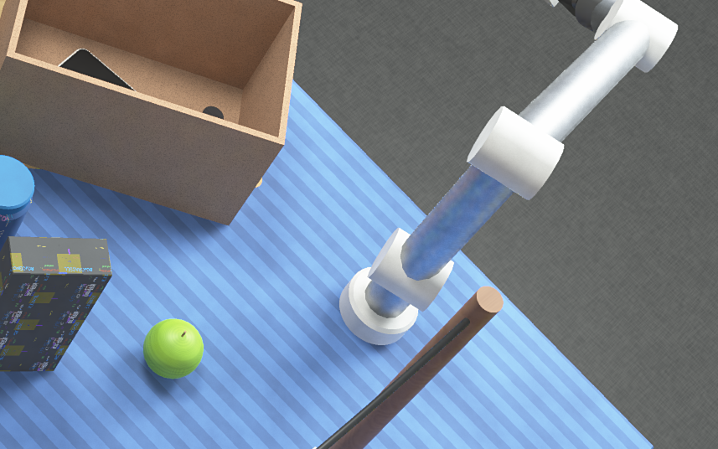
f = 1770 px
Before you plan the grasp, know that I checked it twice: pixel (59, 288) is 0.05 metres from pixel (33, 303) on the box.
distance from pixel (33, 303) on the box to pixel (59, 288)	0.05 metres
